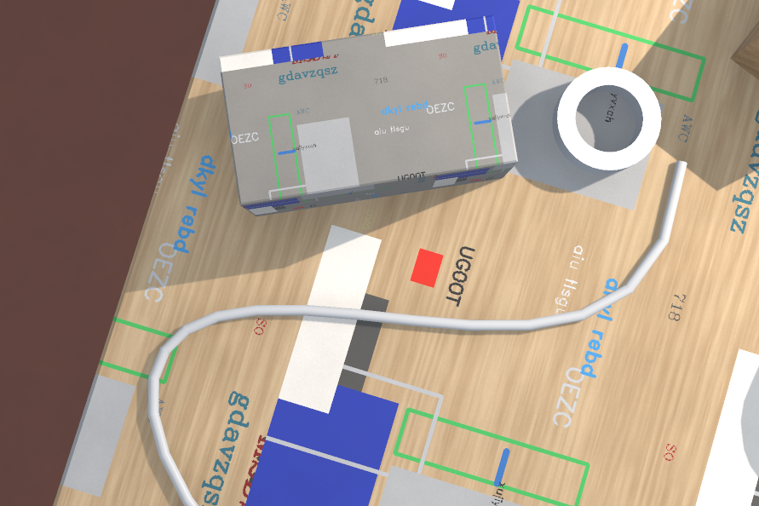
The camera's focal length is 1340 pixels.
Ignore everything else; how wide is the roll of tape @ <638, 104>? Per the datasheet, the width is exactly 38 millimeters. 38 millimeters
